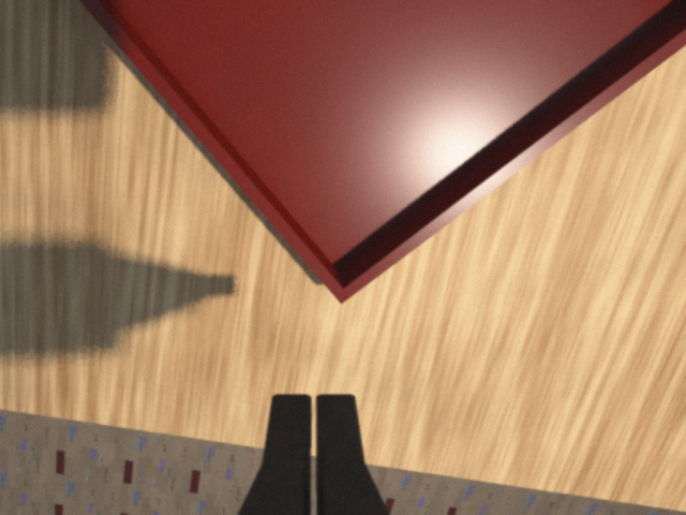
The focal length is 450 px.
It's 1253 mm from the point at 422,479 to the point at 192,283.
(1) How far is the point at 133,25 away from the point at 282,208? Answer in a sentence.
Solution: A string stretched from the point at 133,25 to the point at 282,208 would measure 78 mm.
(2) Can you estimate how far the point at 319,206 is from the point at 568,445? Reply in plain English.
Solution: Straight-line distance, the point at 568,445 to the point at 319,206: 158 mm.
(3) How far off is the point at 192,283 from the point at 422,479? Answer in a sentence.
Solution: The direct distance between the point at 422,479 and the point at 192,283 works out to 1253 mm.
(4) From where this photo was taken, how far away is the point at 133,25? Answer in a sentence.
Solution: Relative to the camera, the point at 133,25 sits at a depth of 147 mm.
